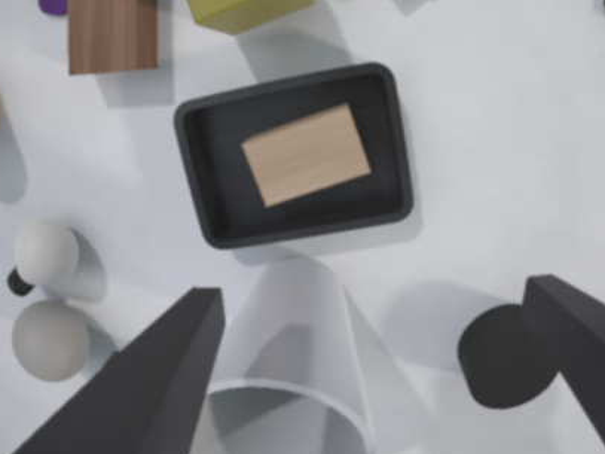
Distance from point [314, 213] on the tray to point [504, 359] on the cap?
12.2 cm.
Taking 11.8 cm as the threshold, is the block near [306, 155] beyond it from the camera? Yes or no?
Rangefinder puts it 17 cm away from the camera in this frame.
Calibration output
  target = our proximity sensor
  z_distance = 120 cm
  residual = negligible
Yes.
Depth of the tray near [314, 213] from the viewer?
20 cm.
